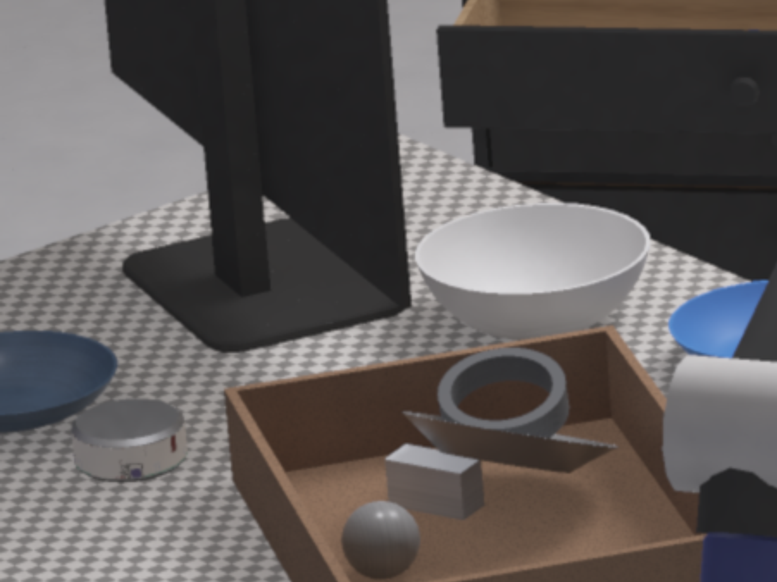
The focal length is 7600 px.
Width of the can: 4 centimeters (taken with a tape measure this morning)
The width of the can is 4 centimeters.
